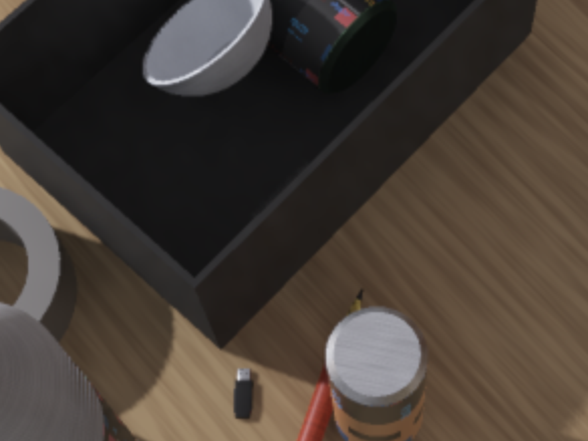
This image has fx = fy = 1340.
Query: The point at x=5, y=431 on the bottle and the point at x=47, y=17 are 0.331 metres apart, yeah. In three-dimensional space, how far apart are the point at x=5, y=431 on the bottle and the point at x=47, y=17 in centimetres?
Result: 33.1 centimeters
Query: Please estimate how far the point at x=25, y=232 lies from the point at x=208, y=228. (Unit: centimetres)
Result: 11.5 centimeters
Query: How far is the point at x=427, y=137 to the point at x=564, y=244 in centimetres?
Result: 11.4 centimeters
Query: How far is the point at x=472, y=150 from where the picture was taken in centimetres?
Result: 87.4 centimeters
